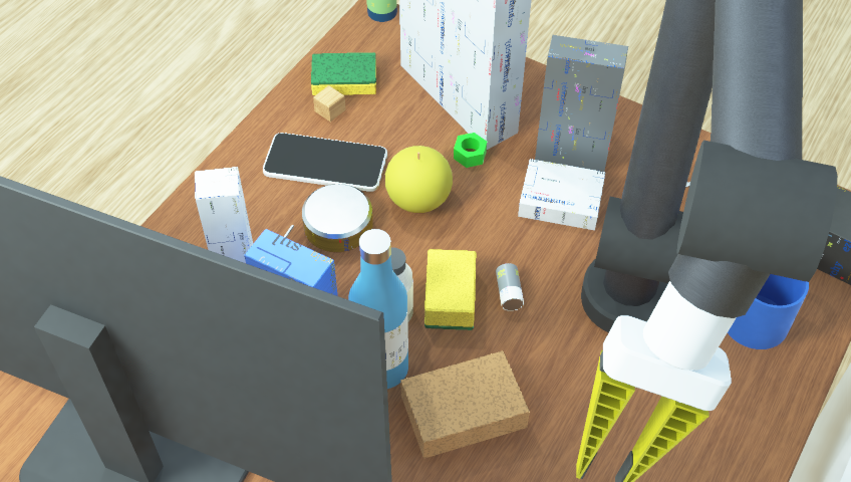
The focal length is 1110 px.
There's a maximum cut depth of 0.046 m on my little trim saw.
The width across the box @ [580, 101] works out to 0.09 m.
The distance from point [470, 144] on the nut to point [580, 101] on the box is 0.18 m.
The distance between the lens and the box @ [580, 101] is 1.33 m.
